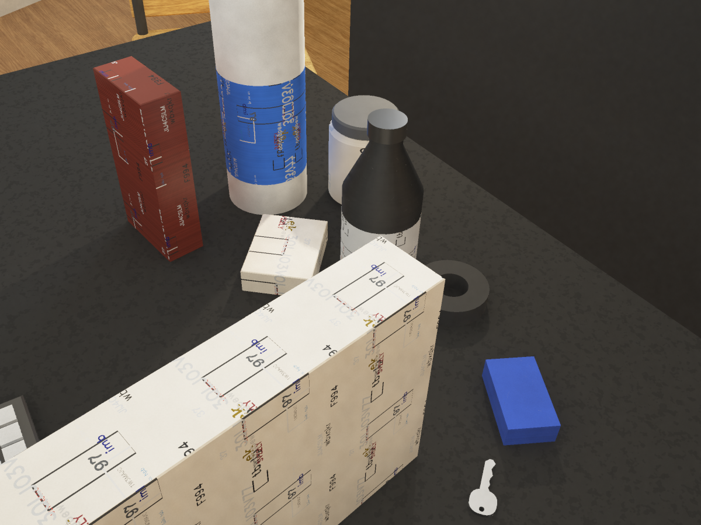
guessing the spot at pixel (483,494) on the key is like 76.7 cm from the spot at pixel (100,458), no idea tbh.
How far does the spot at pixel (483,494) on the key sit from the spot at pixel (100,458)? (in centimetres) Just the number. 30.5
